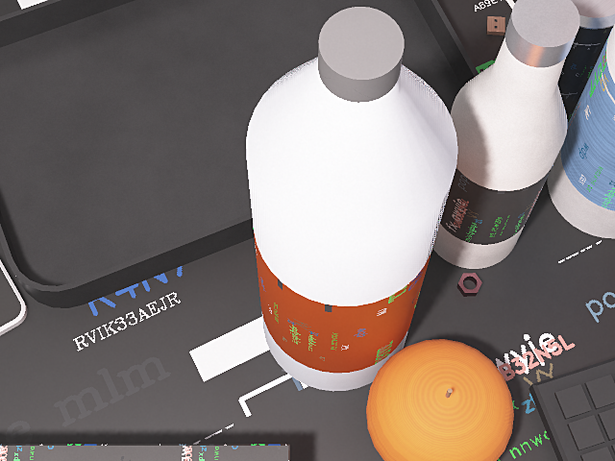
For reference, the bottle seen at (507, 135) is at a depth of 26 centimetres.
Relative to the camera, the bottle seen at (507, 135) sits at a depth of 26 centimetres.
